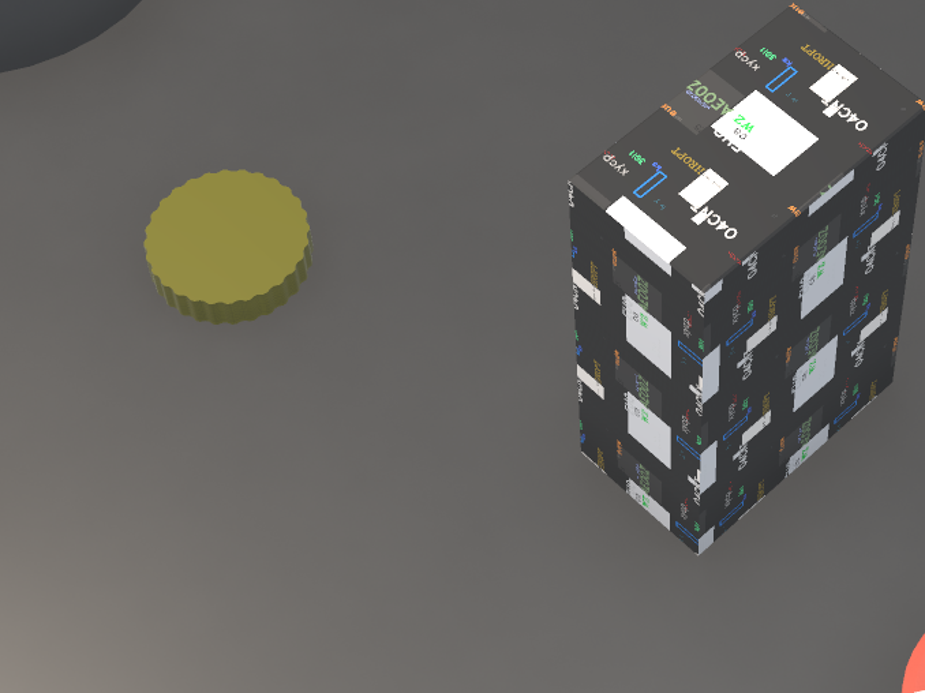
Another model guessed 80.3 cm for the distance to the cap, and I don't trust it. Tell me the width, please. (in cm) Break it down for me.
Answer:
Depth: about 99.6 cm
Endpoints: (147, 263), (310, 231)
Apparent size = sqrt((310 - 147)^2 + (263 - 231)^2) = 166 px
Focal length: about 2690 px
Actual size = depth * apparent size / focal length = 99.6 * 166 / 2690 = 6.1 cm
